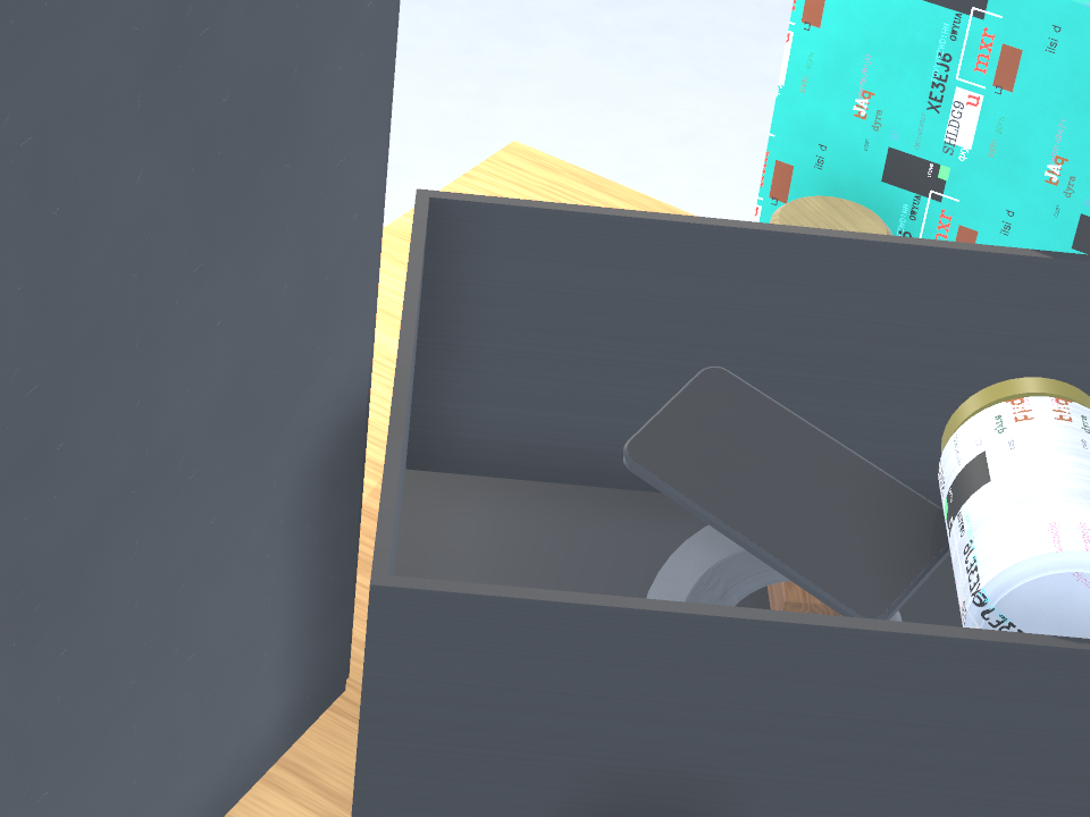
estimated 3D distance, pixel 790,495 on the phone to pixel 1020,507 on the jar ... 13 centimeters
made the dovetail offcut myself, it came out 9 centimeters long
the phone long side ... 15 centimeters
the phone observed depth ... 109 centimeters
